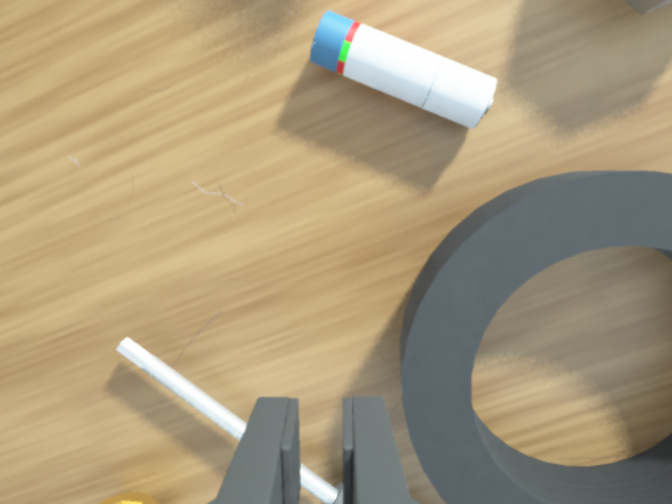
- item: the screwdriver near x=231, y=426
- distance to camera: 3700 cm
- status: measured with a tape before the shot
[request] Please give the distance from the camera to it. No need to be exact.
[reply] That 3700 cm doesn't fit this picture. I'd estimate 15 cm.
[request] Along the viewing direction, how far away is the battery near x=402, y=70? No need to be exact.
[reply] It's roughly 13 cm from the lens.
